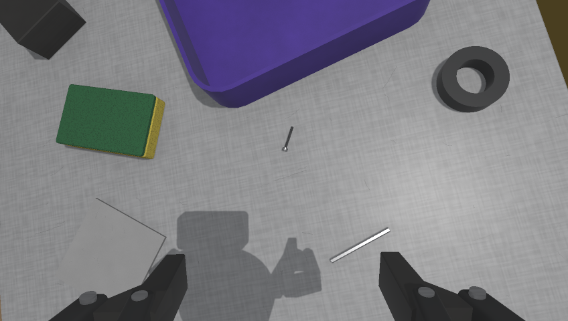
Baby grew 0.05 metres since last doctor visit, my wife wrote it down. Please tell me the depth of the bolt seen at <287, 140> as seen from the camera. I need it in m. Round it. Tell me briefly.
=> Close to 0.35 metres.
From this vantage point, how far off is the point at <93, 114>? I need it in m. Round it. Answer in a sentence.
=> That's 0.36 metres.
